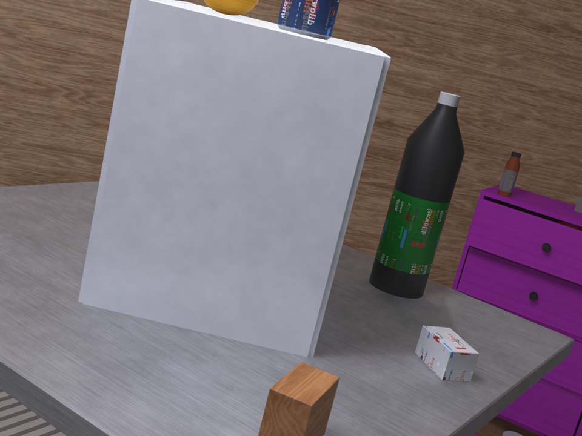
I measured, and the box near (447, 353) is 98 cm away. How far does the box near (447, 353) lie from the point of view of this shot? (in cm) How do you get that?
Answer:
Distance ≈ 98.0 cm (given)
No estimate is needed, so the answer is 98.0 cm.
